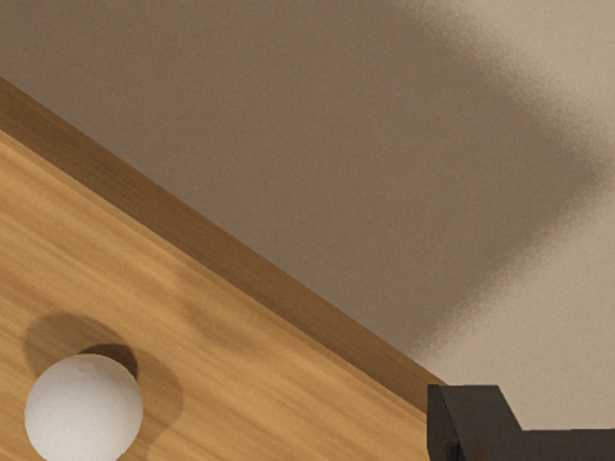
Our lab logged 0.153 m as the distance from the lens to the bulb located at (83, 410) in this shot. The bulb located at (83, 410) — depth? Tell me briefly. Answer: Using the given value, 0.153 m.
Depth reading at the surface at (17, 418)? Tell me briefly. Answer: Depth: 0.185 m.
